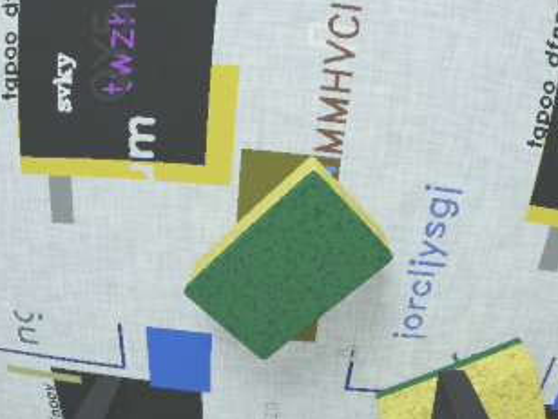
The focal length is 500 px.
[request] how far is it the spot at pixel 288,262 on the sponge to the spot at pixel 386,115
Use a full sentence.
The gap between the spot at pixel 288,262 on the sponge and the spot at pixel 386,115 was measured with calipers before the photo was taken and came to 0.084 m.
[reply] From the spot at pixel 288,262 on the sponge to the spot at pixel 386,115 it is 0.084 m.
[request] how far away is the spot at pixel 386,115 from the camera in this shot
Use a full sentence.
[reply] The spot at pixel 386,115 sits 0.232 m from the camera.
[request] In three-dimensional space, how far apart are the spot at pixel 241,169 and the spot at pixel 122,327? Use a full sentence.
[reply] The direct distance between the spot at pixel 241,169 and the spot at pixel 122,327 works out to 0.12 m.
